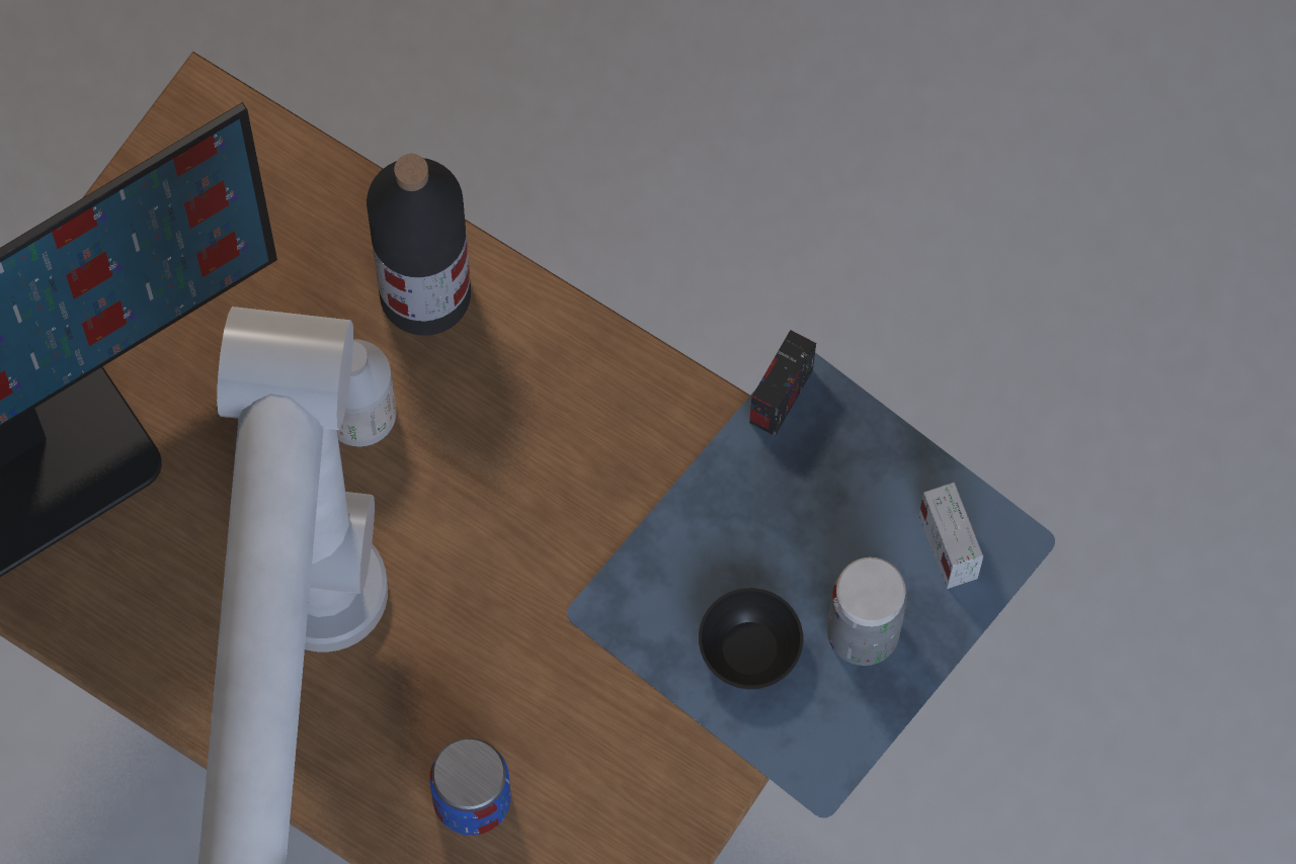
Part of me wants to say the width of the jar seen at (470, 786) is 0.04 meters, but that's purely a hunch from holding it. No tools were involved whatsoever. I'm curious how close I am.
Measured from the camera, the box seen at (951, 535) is 4.09 meters away.
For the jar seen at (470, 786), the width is 0.07 meters.
